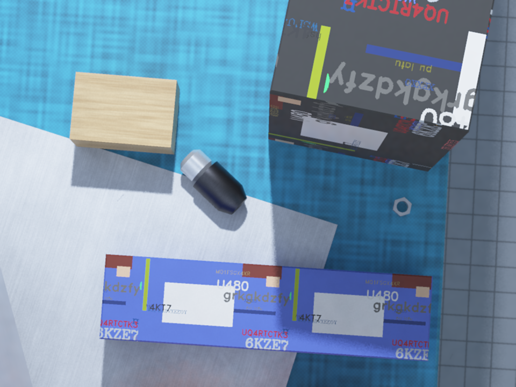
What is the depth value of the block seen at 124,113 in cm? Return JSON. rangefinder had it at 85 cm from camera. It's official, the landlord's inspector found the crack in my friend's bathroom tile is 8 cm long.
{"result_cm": 85}
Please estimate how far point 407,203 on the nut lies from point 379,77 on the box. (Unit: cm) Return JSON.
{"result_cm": 18}
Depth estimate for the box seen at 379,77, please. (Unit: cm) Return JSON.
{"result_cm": 70.8}
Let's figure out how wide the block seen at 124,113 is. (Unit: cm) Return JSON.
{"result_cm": 5.8}
